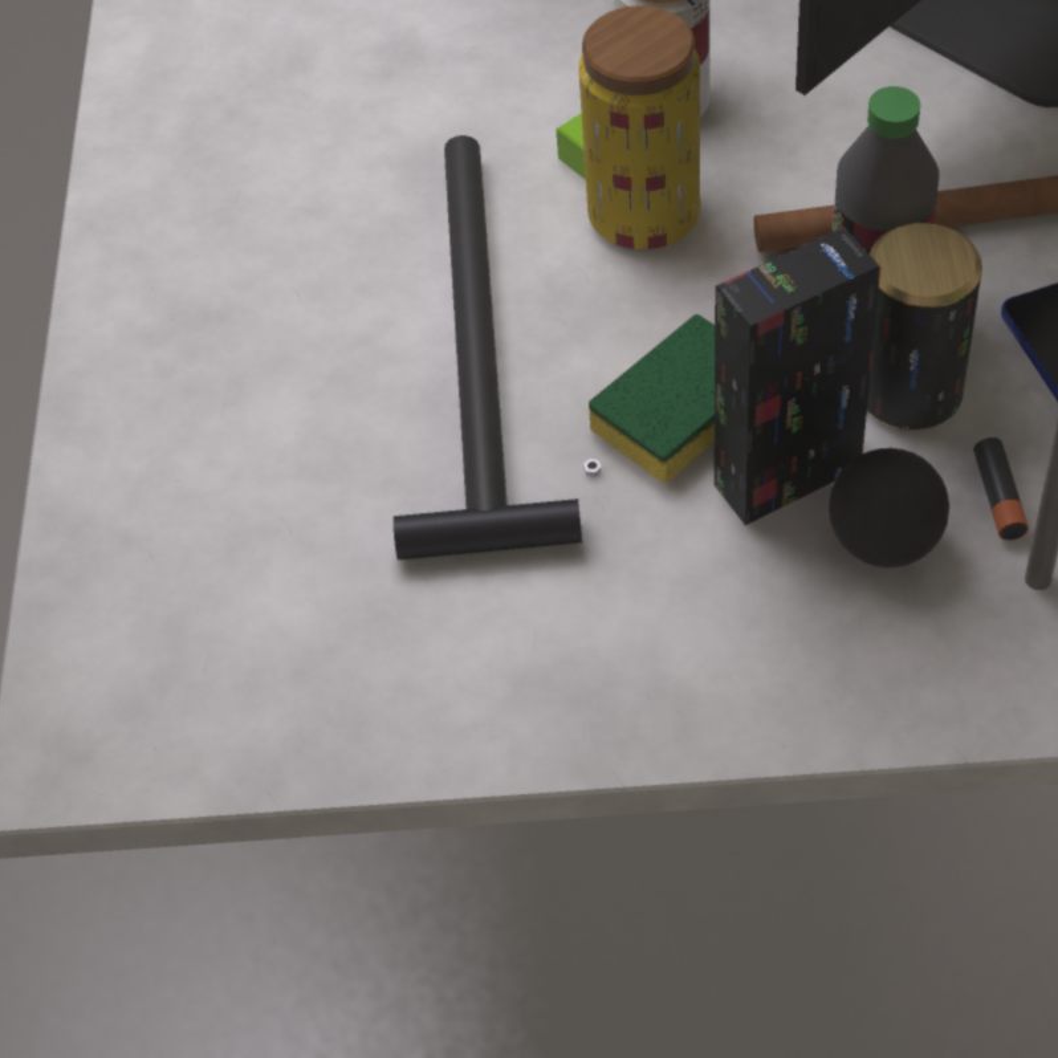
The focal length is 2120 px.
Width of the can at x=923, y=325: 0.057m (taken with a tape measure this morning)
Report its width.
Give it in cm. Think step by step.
Physical span = 5.7 cm (as stated)
Answer: 5.7 cm
